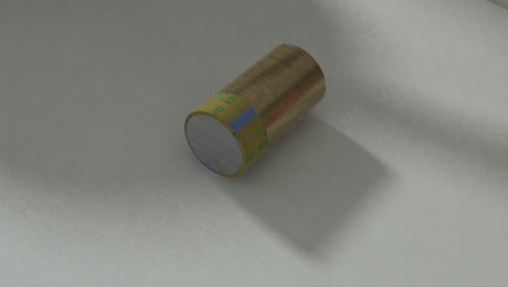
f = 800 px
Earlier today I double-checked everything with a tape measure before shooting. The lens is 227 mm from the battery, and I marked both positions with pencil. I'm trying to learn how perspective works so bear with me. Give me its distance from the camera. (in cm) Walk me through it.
Distance ~ 22.7 cm (your figure)
Answer: 22.7 cm
